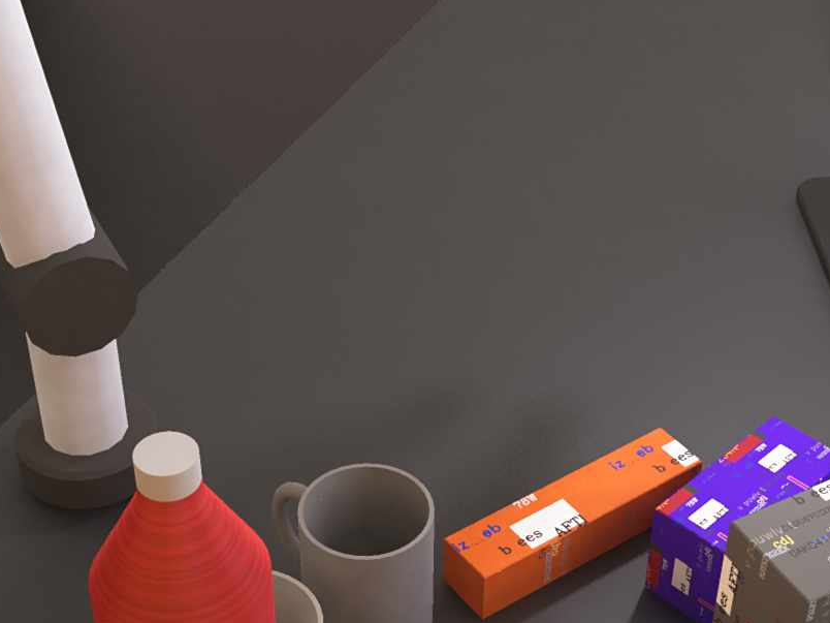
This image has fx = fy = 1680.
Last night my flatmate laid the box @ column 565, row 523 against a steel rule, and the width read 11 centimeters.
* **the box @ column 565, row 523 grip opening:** 11 centimeters
